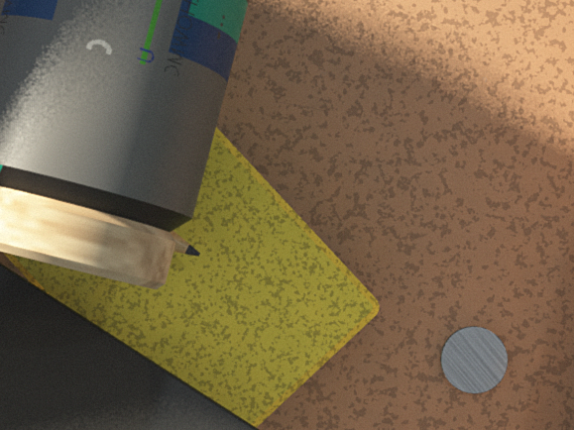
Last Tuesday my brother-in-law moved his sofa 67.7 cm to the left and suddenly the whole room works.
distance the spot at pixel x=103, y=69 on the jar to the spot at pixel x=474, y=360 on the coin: 16.4 cm
